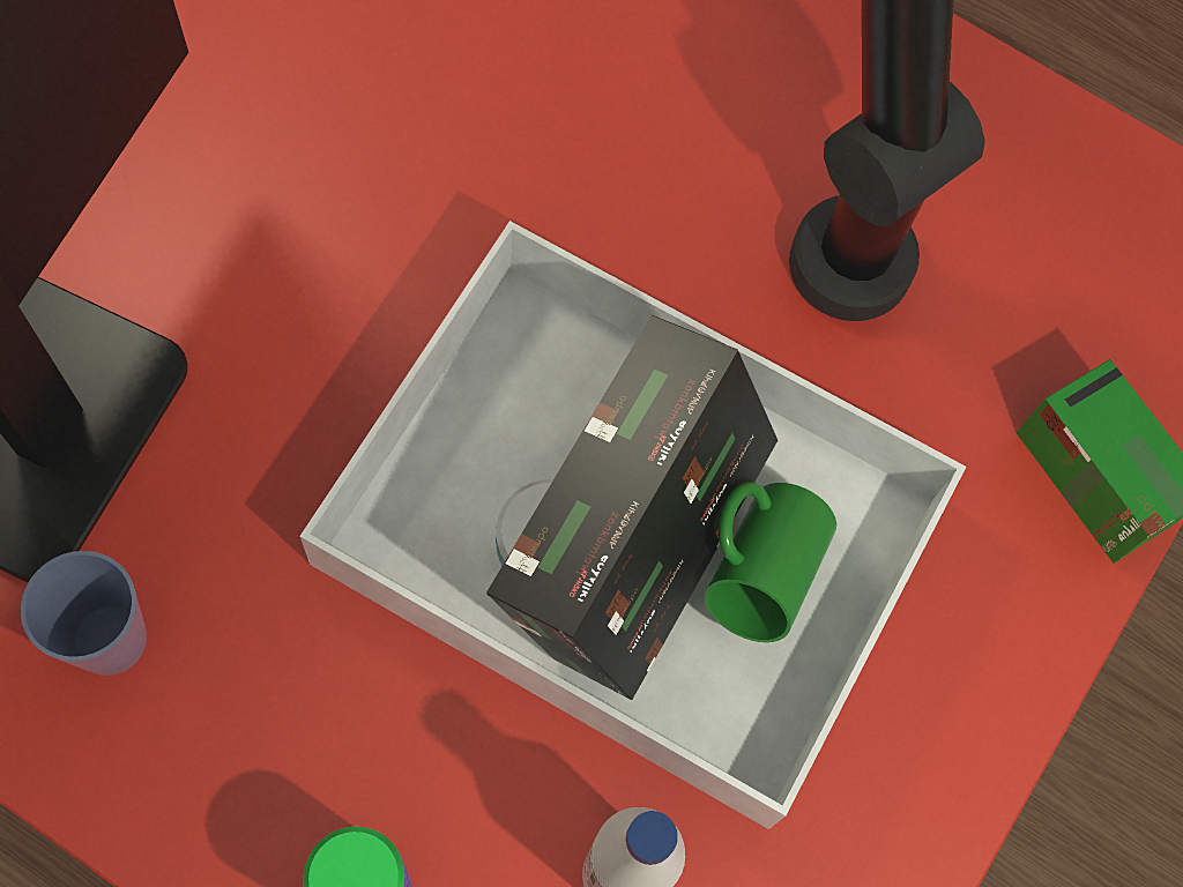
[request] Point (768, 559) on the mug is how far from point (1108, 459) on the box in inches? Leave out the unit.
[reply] 11
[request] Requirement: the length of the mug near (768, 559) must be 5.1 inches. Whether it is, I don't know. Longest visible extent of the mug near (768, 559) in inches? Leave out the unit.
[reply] 4.7
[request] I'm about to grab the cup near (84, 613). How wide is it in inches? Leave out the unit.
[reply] 3.5
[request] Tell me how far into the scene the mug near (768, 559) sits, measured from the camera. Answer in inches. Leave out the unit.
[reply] 47.8
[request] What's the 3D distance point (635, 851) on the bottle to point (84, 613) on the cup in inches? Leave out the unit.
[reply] 19.4
